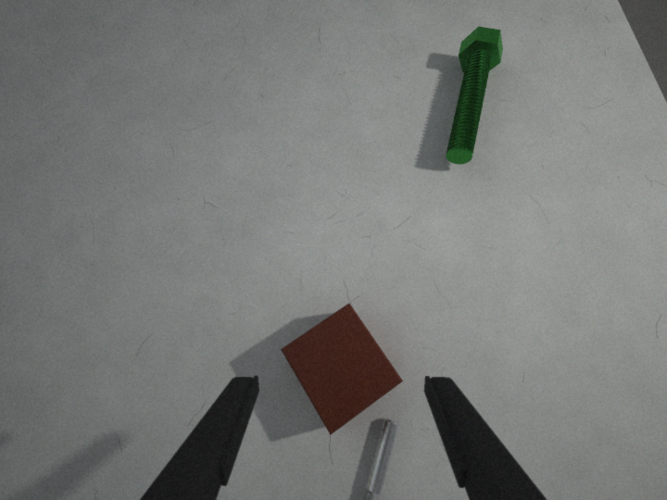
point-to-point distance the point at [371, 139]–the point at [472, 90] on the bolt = 9cm
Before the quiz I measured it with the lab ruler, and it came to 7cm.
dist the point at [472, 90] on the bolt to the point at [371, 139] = 7cm
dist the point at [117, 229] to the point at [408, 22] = 26cm
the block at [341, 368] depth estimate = 15cm
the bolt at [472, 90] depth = 21cm
